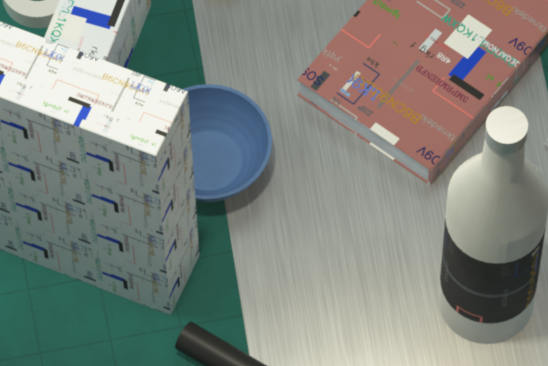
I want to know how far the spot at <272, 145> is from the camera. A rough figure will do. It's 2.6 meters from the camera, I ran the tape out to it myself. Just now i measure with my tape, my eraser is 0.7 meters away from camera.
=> 2.6 meters
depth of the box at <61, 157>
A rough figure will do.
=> 2.4 meters
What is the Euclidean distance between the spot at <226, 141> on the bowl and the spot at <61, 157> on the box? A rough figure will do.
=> 0.3 meters
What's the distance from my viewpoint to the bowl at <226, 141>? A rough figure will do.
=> 2.6 meters
